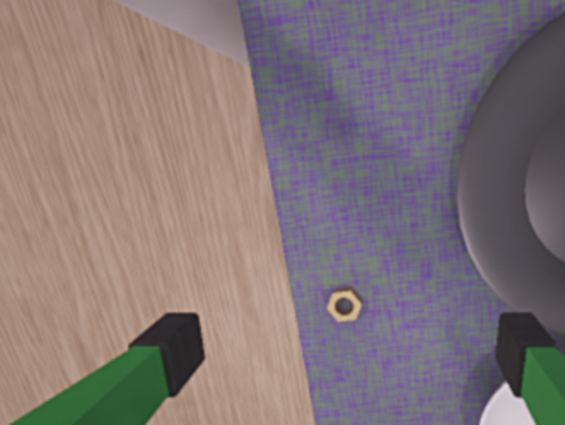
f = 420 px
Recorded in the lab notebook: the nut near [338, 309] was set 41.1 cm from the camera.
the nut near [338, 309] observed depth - 41.1 cm
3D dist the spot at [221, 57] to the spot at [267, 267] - 65.6 cm
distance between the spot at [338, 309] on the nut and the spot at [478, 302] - 14.2 cm
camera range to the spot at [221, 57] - 140.9 cm
